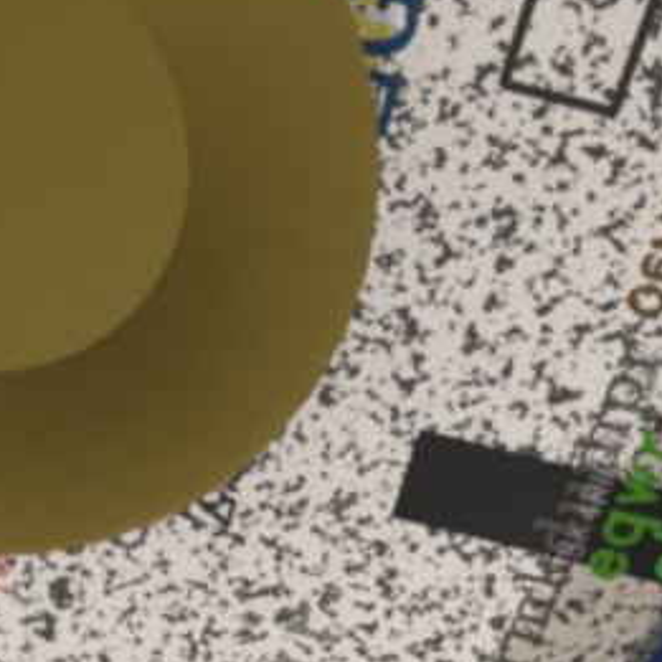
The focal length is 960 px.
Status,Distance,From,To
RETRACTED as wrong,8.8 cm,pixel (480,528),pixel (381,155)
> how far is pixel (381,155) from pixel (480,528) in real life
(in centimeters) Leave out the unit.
8
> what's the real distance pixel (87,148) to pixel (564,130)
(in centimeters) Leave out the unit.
8.3
